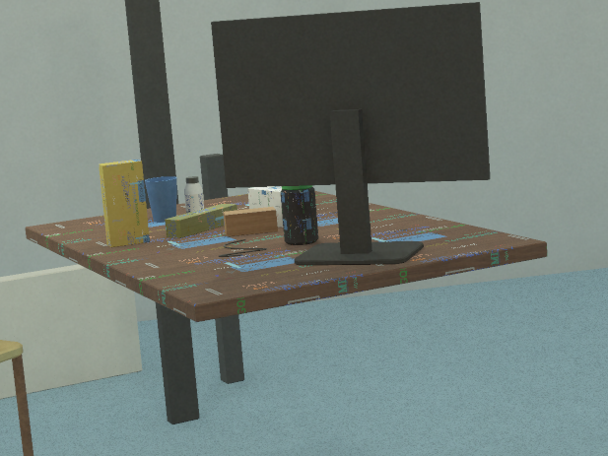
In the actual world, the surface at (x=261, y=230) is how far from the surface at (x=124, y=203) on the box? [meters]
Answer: The distance is about 0.3 m.
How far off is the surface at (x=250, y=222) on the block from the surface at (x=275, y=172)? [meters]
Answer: ~0.32 m
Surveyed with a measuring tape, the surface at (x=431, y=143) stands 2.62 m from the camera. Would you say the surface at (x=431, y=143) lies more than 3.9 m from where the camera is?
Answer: Nope.
